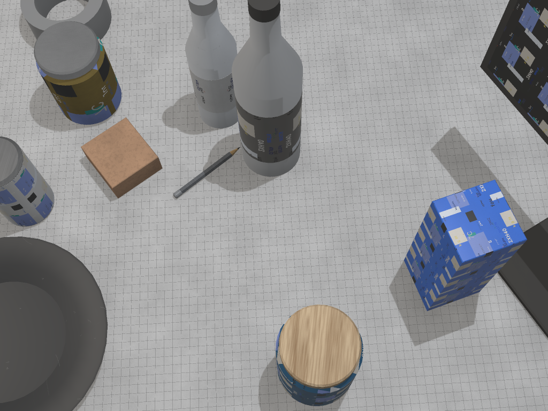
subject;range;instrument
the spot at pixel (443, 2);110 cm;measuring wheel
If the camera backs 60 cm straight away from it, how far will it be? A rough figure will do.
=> 170 cm
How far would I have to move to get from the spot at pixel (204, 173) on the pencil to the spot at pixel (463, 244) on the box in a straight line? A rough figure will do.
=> 40 cm
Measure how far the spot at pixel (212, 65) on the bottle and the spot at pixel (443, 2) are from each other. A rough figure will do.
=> 44 cm
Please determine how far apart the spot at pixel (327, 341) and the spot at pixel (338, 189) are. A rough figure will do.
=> 28 cm
